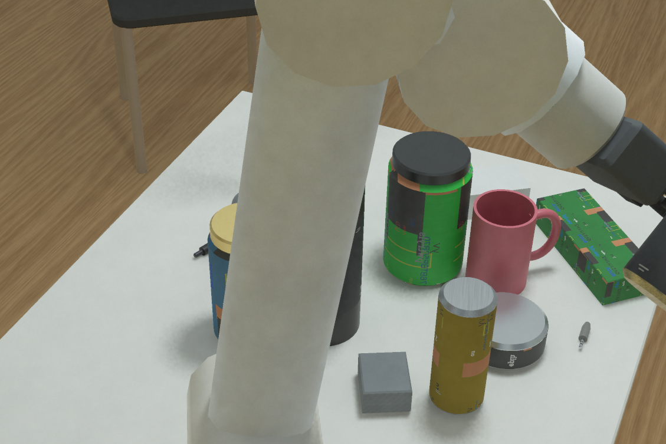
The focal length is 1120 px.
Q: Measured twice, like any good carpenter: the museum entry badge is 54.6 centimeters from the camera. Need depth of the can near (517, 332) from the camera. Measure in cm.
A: ~110.5 centimeters
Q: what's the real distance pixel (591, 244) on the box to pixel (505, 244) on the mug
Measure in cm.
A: ~12.5 centimeters
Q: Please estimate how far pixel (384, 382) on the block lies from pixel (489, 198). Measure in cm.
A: ~25 centimeters
